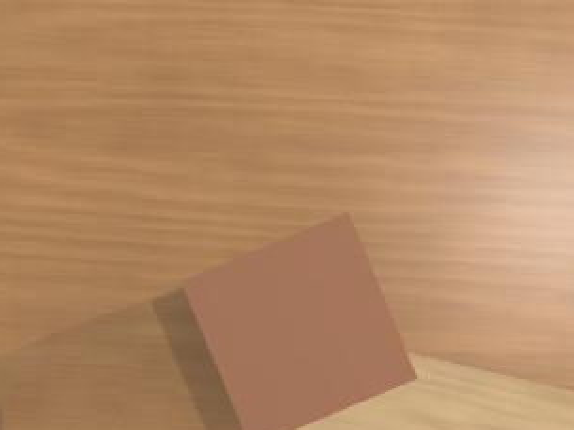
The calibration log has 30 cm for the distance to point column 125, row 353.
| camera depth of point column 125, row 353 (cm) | 30 |
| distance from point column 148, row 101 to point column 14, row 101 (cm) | 3.9 |
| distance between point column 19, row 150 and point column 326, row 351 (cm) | 11.7 |
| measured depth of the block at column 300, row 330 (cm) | 25 |
